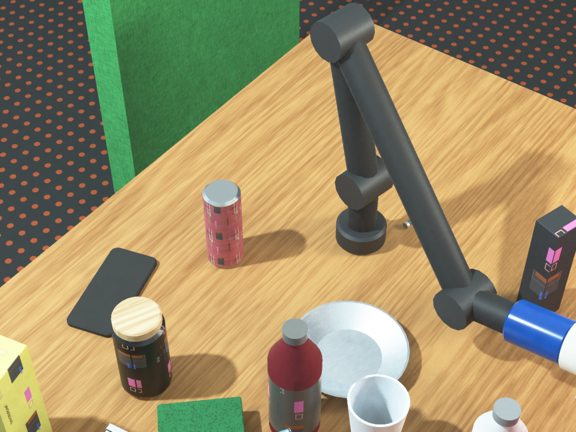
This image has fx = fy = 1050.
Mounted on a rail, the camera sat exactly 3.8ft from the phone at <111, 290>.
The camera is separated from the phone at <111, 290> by 3.8ft.
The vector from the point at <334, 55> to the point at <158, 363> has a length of 1.1ft.
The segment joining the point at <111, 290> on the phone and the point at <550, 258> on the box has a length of 1.5ft.
